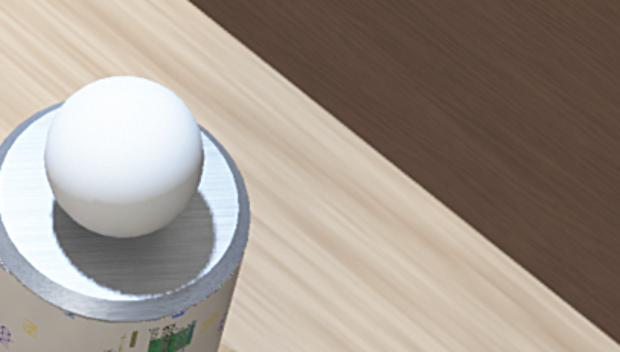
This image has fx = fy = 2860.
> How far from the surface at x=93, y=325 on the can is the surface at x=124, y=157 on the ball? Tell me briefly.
Roughly 5 centimetres.
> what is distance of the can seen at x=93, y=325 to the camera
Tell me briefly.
About 76 centimetres.
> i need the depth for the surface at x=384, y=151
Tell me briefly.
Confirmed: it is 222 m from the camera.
Roughly 222 centimetres. The 222 m figure must have the wrong number or unit.
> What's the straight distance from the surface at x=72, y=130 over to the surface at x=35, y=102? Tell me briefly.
Looks like 31 centimetres.
